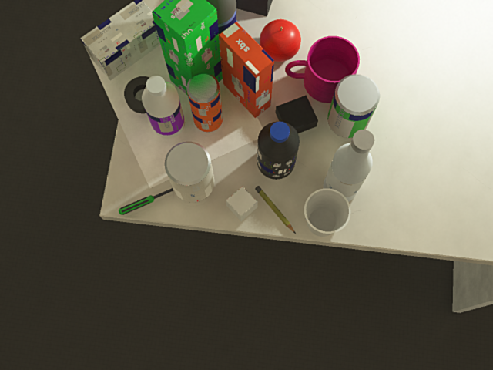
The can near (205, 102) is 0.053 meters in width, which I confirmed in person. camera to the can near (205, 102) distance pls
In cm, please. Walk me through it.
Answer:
Physical size = 5.3 cm, as given
Edge pixels: (190, 104), (220, 100)
Apparent size = sqrt((220 - 190)^2 + (104 - 100)^2) = 30 px
Focal length: about 610 px
Depth = focal length * physical size / apparent size = 610 * 5.3 / 30 = 107.8 cm
